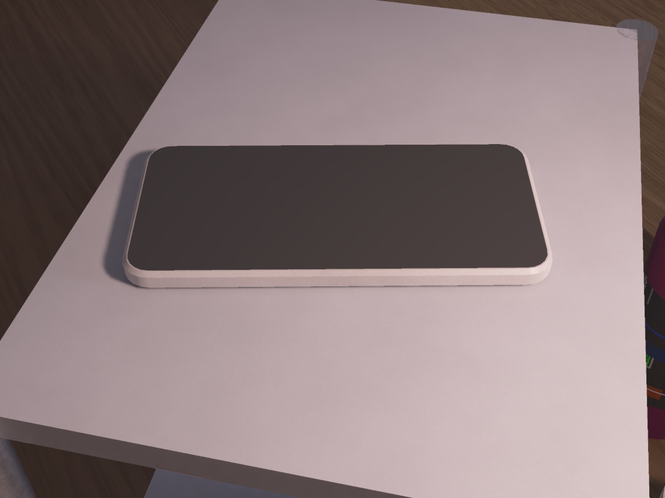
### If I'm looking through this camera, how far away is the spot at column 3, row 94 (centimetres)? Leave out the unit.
106.8

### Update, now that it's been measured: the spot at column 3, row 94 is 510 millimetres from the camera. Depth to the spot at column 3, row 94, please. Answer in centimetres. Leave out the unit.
51

